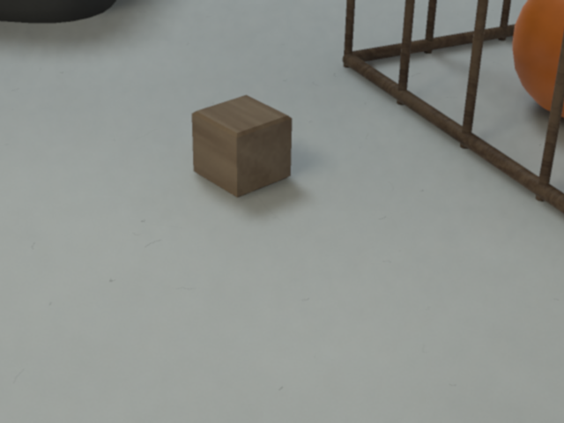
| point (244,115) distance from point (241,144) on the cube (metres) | 0.016 |
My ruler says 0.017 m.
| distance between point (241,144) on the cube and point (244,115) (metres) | 0.017 |
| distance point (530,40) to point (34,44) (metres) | 0.256 |
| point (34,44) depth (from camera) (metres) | 0.517 |
